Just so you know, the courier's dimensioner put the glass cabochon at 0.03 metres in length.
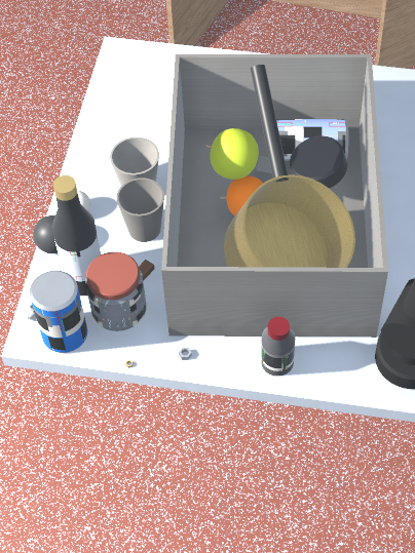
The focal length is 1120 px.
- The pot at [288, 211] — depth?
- 1.68 metres
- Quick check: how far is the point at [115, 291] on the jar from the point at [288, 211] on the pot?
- 0.3 metres
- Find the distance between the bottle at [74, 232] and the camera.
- 1.55 metres
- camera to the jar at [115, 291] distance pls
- 1.56 metres
